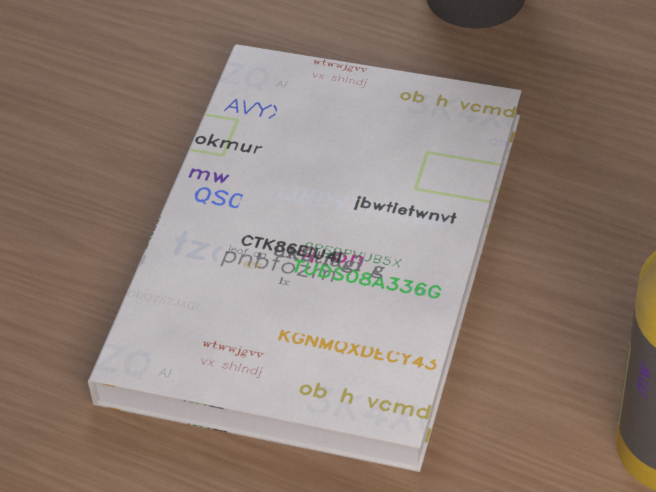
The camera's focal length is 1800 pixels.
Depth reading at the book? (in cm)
It's roughly 83.3 centimetres from the lens.
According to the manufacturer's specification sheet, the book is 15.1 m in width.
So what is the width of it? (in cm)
Roughly 15.1 centimetres. The 15.1 m figure must have the wrong number or unit.
